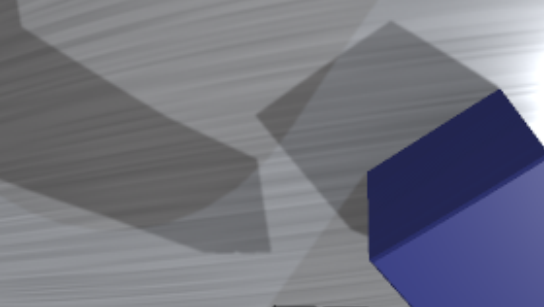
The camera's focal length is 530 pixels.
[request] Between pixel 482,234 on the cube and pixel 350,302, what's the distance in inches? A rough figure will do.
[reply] 2
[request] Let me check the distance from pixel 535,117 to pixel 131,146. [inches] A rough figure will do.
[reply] 3
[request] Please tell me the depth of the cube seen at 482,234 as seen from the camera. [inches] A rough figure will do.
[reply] 3
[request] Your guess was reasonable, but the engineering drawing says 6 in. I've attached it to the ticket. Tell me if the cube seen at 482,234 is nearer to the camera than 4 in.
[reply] no
